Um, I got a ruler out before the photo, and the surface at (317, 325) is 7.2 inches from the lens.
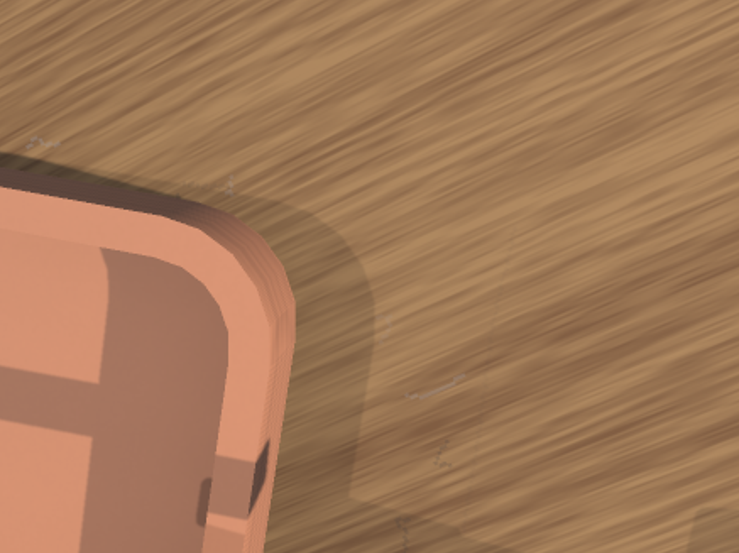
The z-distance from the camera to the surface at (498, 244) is 7 inches.
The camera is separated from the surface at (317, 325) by 7.2 inches.
